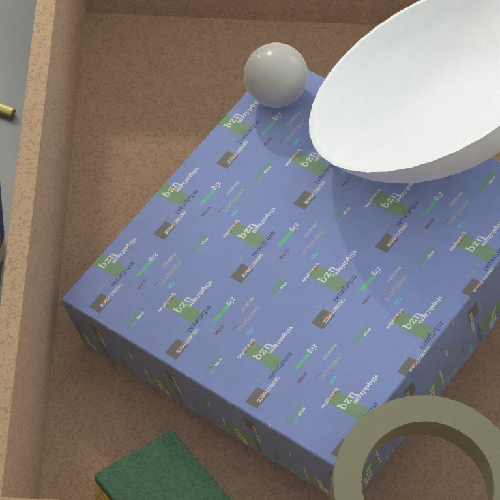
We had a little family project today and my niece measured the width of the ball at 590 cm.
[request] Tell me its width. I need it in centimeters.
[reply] Roughly 4.2 cm. The 590 cm figure must have the wrong number or unit.
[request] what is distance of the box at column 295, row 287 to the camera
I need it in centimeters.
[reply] 114.4 cm
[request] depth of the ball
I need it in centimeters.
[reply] 119.2 cm
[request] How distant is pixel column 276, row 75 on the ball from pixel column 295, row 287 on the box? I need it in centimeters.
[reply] 14.8 cm
